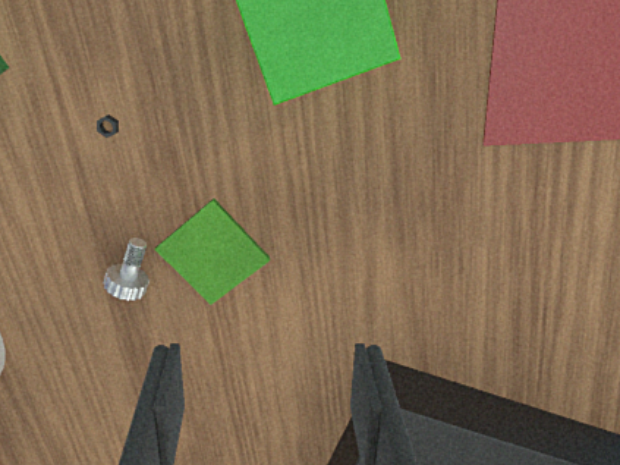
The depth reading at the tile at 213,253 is 11.8 inches.
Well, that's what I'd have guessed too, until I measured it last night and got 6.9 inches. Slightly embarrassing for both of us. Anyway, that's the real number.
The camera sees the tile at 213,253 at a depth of 6.9 inches.
